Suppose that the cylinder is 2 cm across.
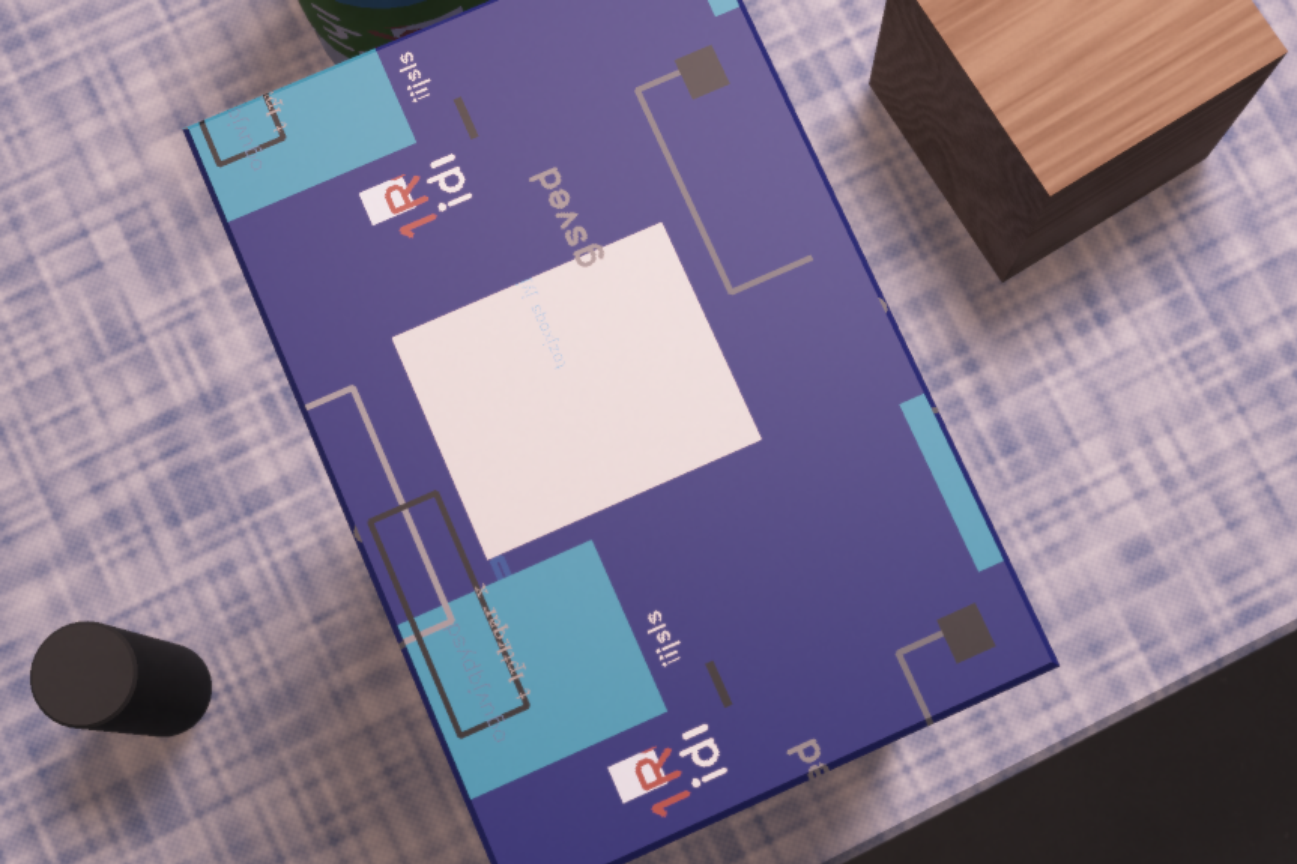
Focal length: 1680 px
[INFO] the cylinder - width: 2 cm
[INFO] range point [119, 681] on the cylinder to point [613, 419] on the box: 16 cm
